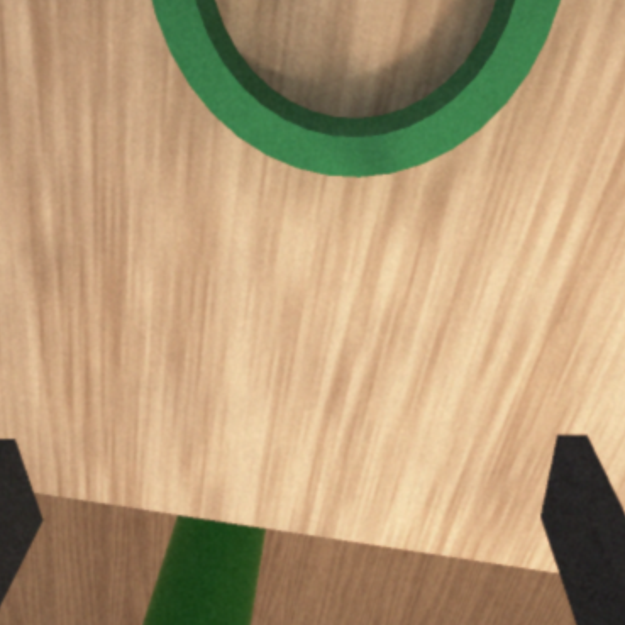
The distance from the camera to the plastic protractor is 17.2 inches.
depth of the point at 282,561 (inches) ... 52
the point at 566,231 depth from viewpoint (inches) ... 8.3
